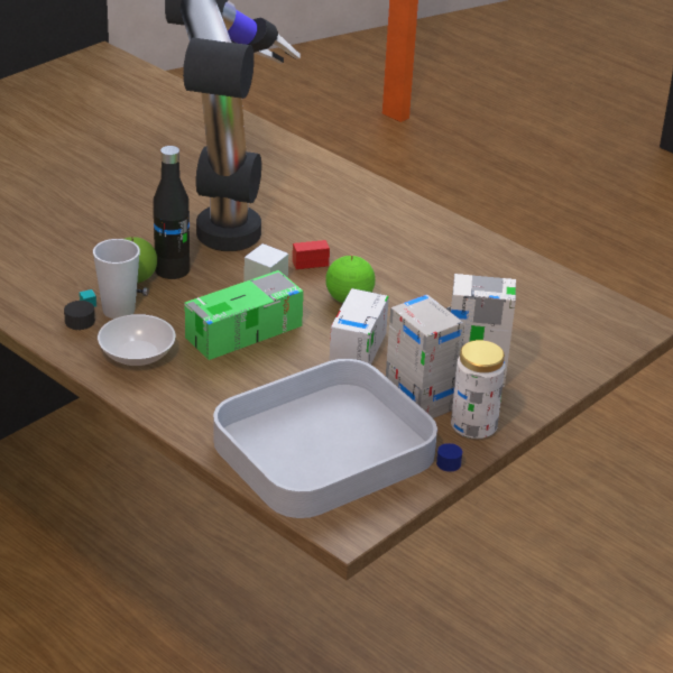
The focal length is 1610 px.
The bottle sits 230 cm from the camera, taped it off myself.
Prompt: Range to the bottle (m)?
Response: The depth is 2.3 m.

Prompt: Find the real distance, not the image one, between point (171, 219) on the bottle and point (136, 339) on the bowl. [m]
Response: It comes to 0.19 m.

